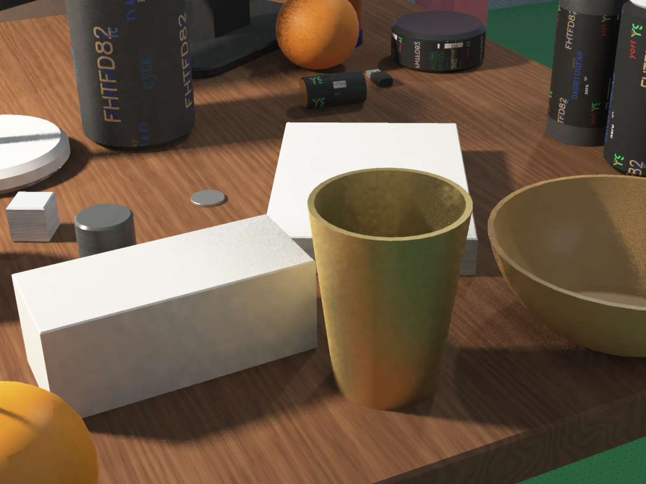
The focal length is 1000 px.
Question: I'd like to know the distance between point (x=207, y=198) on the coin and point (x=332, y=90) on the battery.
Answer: Straight line: 18.5 cm.

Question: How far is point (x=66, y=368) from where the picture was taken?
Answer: I'd estimate 45 cm.

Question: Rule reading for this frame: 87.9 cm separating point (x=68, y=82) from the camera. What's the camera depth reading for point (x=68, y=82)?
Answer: The depth is 87.9 cm.

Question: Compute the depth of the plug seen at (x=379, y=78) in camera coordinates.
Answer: That's 85.3 cm.

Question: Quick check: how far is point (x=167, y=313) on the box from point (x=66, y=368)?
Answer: I get 5.1 cm.

